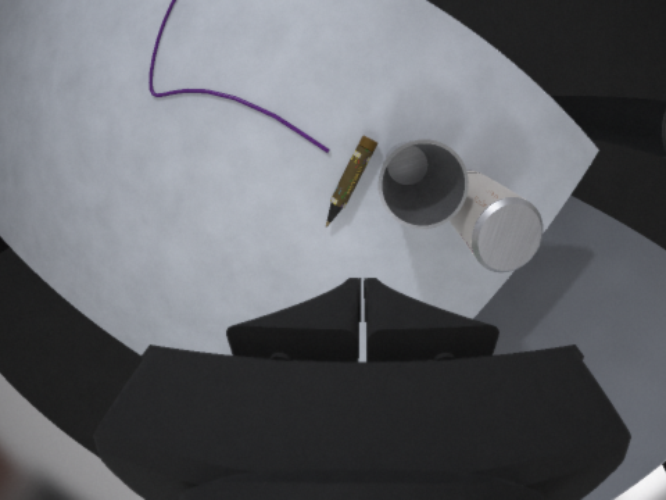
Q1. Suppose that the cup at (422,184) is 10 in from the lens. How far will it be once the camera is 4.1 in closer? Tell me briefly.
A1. It works out to 5.9 in.

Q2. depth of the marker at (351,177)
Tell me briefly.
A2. The depth is 10.1 in.

